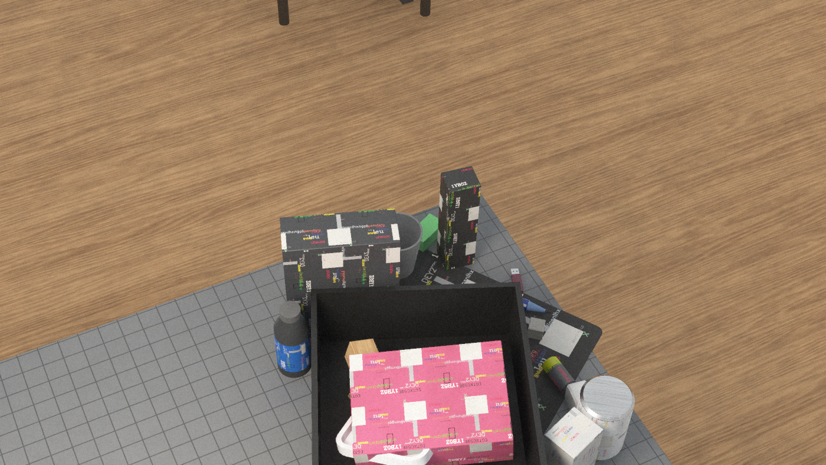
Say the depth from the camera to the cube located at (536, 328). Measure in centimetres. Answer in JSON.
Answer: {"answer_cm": 184}
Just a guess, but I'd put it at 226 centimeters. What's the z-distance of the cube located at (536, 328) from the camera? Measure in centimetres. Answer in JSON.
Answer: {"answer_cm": 184}
